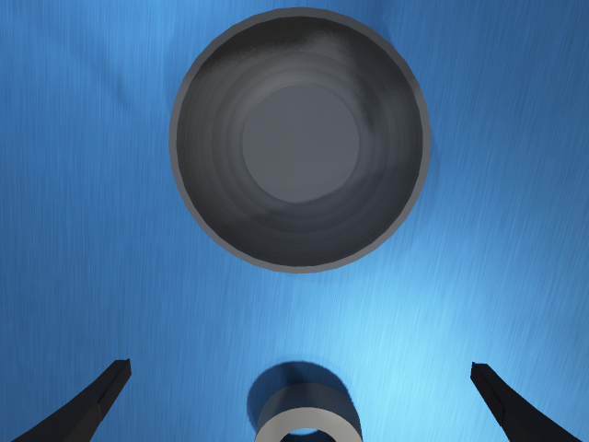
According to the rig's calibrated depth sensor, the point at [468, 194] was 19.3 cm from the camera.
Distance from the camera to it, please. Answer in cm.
19.3

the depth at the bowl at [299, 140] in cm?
18.7

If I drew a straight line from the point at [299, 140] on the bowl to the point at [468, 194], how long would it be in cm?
8.2

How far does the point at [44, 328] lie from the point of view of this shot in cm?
22

